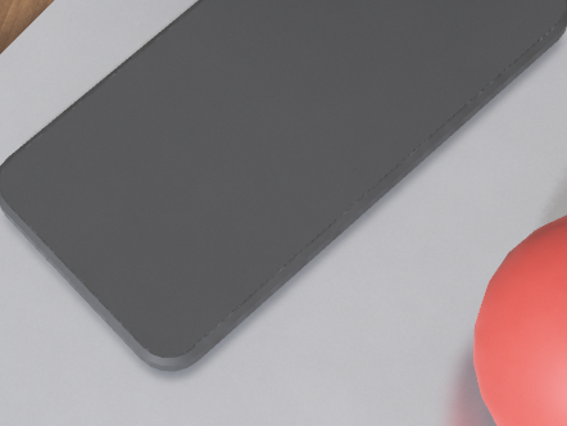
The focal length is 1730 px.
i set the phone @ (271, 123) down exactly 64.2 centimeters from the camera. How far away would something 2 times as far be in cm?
128.4 centimeters

